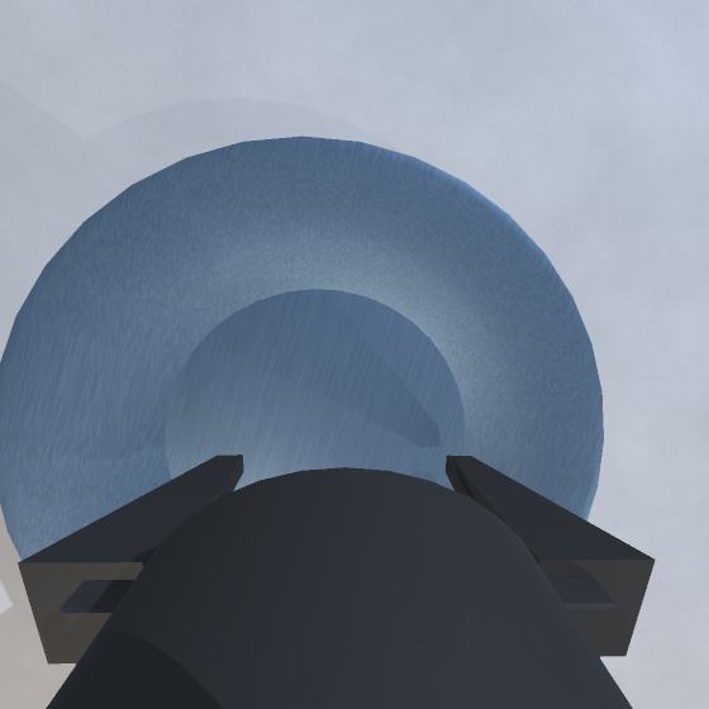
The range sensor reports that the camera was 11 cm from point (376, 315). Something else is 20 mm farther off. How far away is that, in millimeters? 130 mm
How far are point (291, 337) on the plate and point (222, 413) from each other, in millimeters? about 35 mm
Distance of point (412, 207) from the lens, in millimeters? about 96 mm
